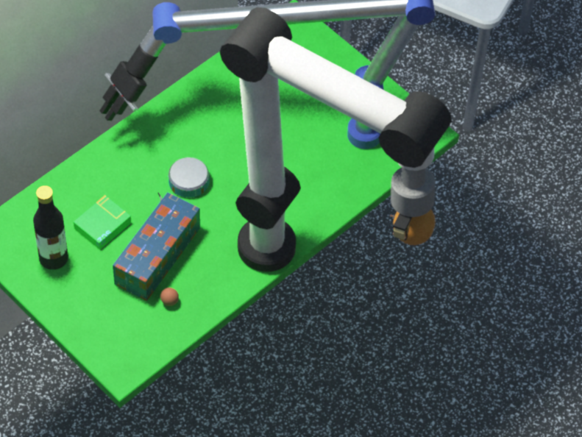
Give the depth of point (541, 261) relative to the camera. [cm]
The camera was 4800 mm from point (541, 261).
480 centimetres
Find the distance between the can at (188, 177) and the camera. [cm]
384 centimetres
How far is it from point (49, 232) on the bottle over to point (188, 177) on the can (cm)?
35 centimetres
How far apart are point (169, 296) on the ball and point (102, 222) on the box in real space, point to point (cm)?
23 centimetres
